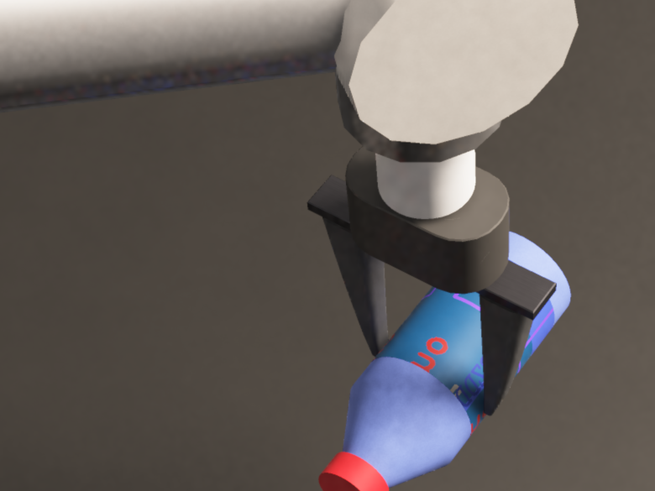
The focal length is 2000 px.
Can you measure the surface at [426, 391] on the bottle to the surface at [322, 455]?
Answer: around 11.4 inches
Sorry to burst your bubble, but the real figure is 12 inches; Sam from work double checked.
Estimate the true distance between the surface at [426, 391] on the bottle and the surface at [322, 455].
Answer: 12 inches
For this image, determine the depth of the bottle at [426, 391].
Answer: around 37.6 inches
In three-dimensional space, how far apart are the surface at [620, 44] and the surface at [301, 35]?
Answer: around 31.2 inches
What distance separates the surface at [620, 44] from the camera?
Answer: around 58.6 inches
